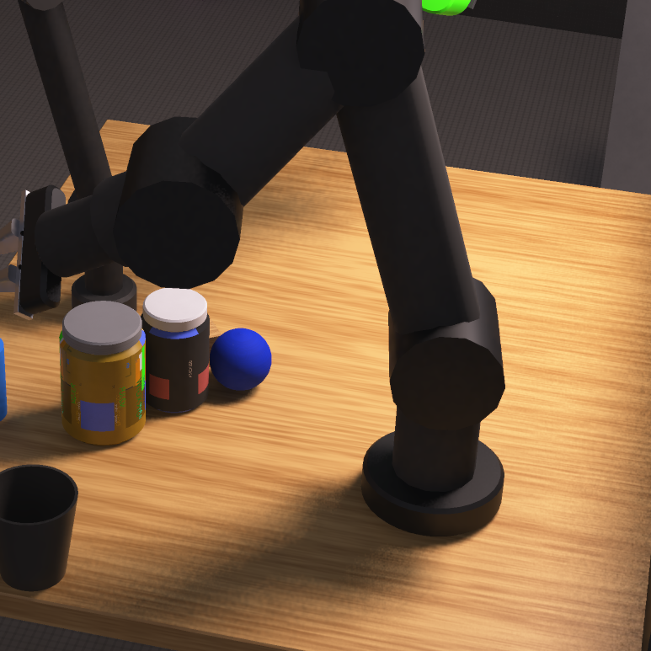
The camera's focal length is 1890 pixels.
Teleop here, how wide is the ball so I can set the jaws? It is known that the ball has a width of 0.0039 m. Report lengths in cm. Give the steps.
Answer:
0.0039 m can't be right, so I'll go by the picture.
Depth ≈ 199.7 cm
Edge pixels: (210, 359), (271, 359)
Apparent size = 271 - 210 = 61 px
True size = depth · apparent size / focal length = 199.7 · 61 / 1890 = 6.4 cm
